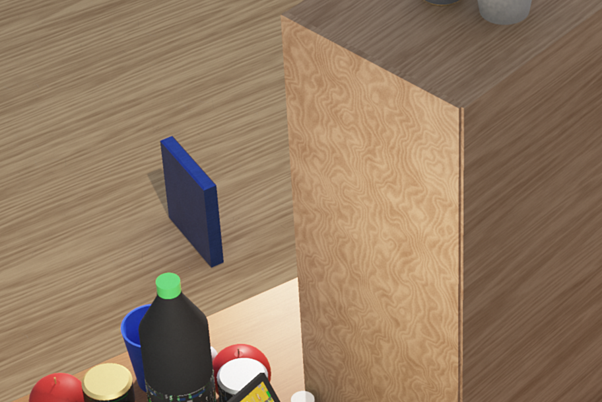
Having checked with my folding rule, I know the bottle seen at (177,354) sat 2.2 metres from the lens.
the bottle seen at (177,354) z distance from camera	2.2 metres
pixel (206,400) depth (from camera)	2.3 metres
